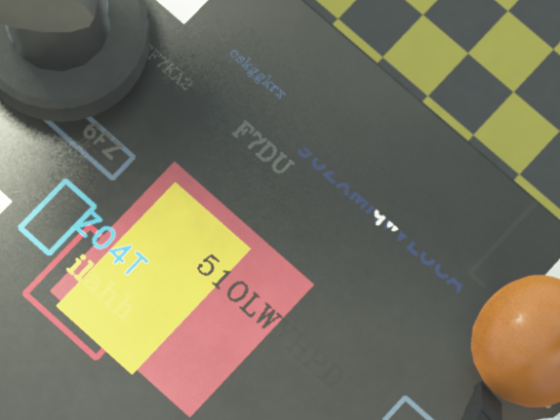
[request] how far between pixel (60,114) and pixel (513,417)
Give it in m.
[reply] 0.33 m
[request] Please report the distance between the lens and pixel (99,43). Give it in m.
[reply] 1.85 m
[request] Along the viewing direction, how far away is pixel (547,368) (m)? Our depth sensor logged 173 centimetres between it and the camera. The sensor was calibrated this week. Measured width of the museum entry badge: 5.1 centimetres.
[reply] 1.73 m
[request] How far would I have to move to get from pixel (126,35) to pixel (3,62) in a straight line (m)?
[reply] 0.08 m
